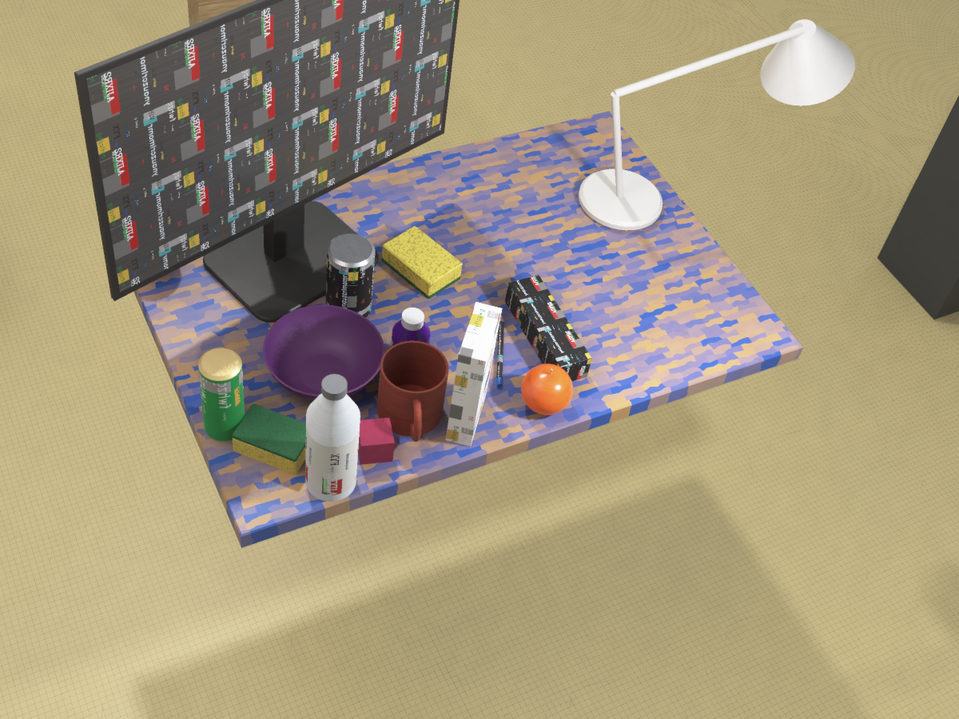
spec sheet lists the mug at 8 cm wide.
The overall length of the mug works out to 12 cm.
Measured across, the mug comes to 8 cm.
